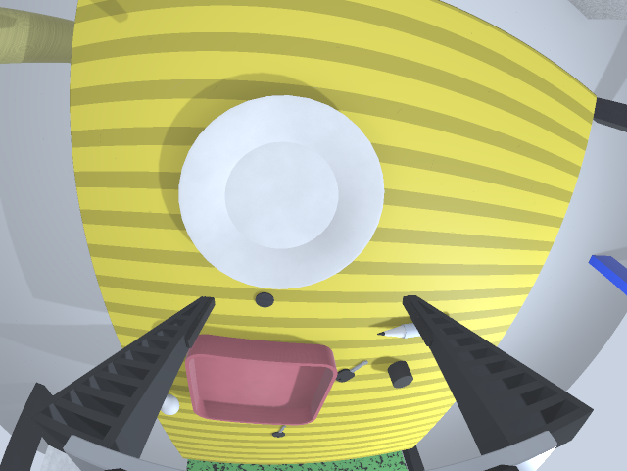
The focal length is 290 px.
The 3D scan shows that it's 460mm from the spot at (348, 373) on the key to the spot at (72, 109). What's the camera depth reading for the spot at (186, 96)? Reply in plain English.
Seen from the camera, the spot at (186, 96) lies at a depth of 203mm.
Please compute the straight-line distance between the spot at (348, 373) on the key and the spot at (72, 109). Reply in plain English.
Measured point to point, the spot at (348, 373) on the key and the spot at (72, 109) are 460mm apart.
